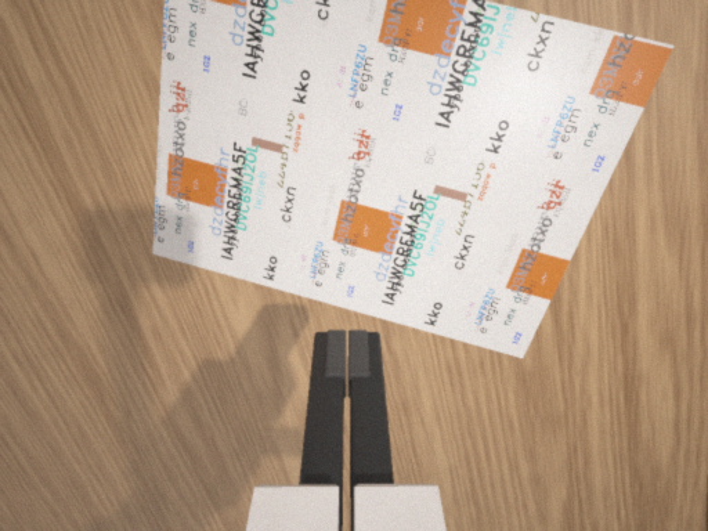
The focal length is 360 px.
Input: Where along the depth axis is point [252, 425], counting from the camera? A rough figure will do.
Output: 32 cm.
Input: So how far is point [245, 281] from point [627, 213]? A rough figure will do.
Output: 27 cm.
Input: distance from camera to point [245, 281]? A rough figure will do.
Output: 28 cm.
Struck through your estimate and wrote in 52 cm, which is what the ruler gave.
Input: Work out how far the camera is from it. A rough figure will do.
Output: 52 cm.
